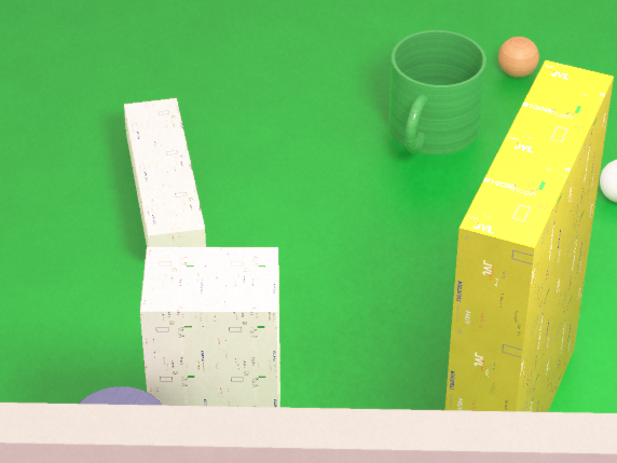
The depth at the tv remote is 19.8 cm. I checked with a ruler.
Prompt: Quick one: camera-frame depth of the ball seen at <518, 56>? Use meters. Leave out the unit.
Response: 1.755

